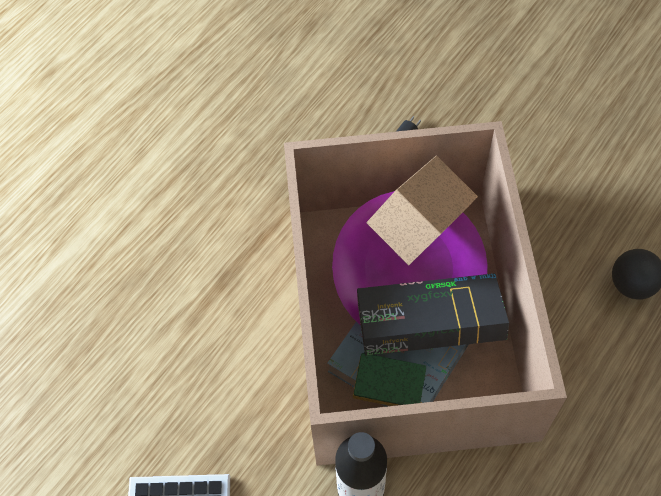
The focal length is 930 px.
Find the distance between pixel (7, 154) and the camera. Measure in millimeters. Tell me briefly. Estimated at 1479 millimetres.
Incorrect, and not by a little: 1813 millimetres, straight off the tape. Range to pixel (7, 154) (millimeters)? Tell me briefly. 1813 millimetres from the camera.
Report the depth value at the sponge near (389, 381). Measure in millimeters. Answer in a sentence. The camera is 1467 millimetres from the sponge near (389, 381).
